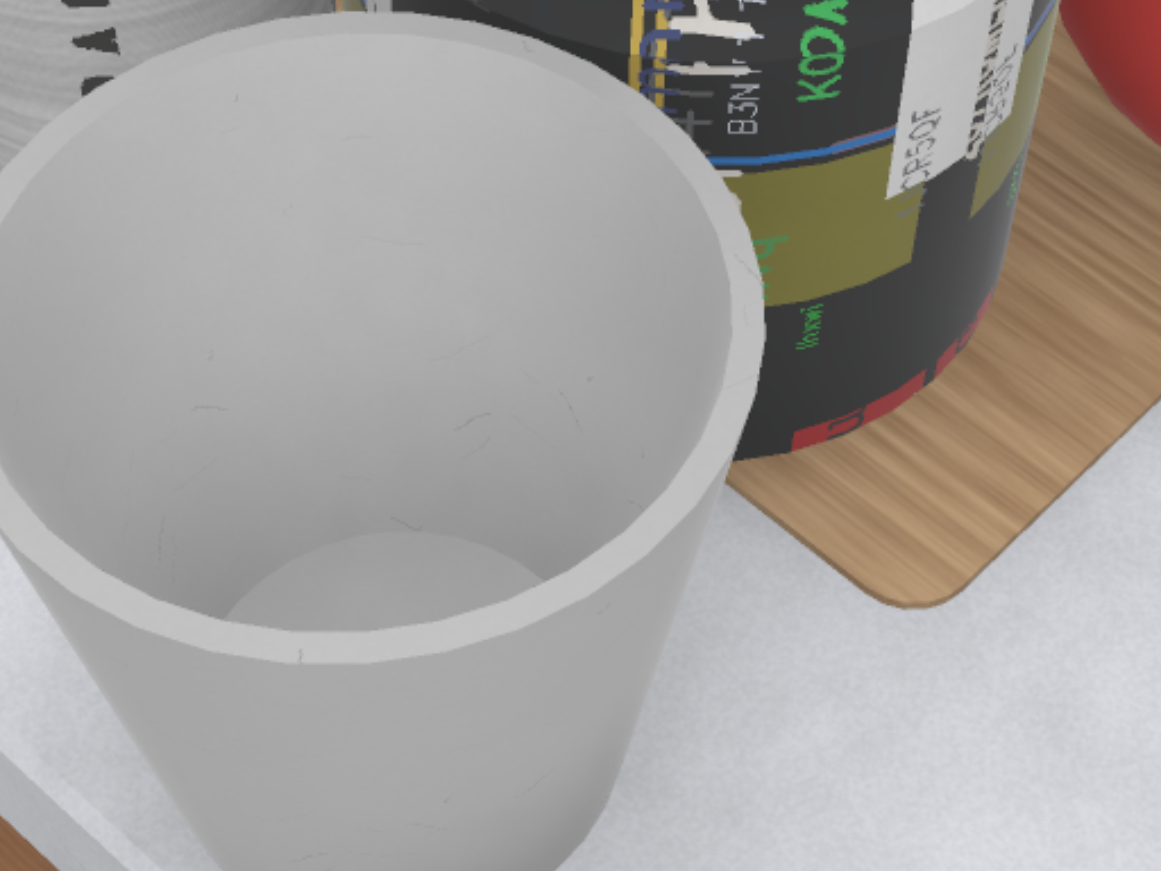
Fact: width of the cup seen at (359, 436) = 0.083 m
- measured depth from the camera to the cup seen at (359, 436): 0.335 m
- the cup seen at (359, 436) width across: 0.083 m
